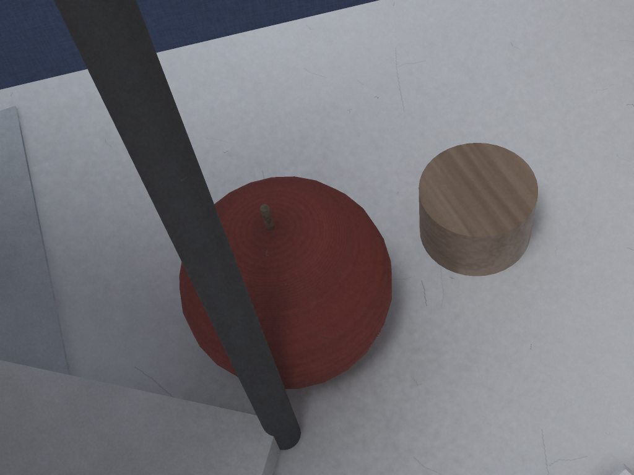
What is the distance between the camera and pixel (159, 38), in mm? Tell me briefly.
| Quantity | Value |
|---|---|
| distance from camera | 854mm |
No need to estimate: it's 854 millimeters.
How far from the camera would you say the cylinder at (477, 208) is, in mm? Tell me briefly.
The camera is 311 millimeters from the cylinder at (477, 208).
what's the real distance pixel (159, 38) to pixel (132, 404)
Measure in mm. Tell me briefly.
It comes to 628 millimeters.
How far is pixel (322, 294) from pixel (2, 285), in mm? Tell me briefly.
Straight line: 164 millimeters.
